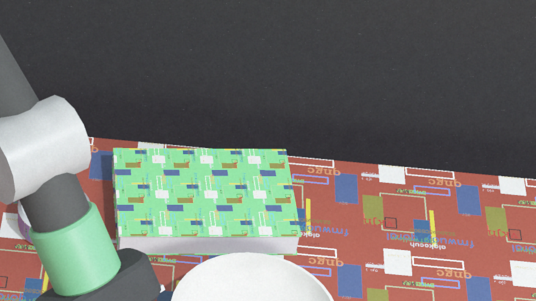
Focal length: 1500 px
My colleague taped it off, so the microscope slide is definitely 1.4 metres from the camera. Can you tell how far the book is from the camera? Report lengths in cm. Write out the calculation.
Actual span ≈ 21.3 cm
Edge pixels: (114, 201), (294, 201)
Apparent span = 294 − 114 = 180 px
Depth = focal length × actual span ÷ apparent span = 1500 × 21.3 ÷ 180 = 177.5 cm
